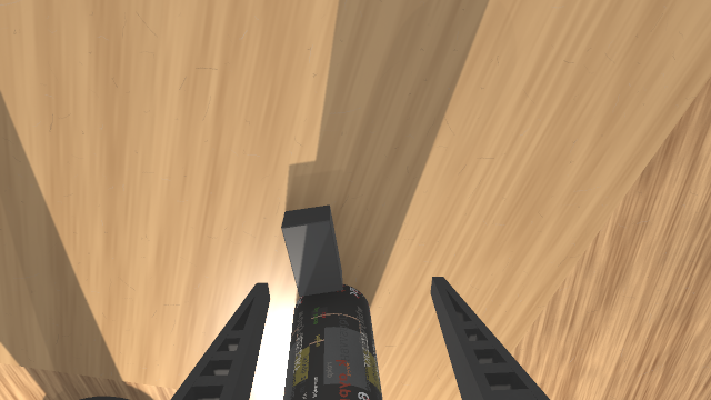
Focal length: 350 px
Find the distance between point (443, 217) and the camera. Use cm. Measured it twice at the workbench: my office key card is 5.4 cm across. Roughly 22 cm.
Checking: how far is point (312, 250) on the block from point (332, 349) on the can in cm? Around 5 cm, point to point.
